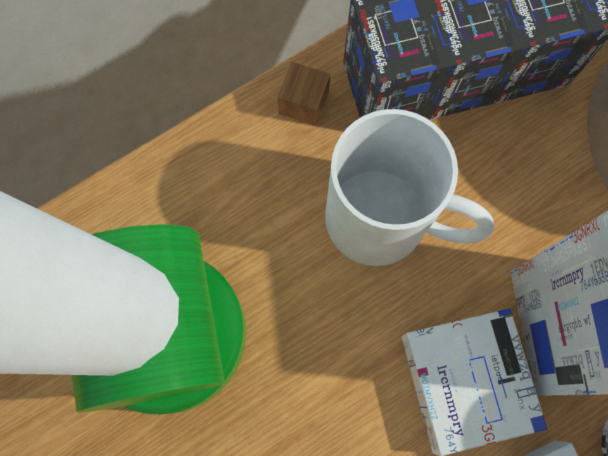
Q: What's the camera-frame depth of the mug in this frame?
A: 525 millimeters
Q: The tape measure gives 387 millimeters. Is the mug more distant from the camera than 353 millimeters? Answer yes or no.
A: yes
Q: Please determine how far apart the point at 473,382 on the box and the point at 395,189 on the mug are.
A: 112 millimeters
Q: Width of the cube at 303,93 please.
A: 25 millimeters
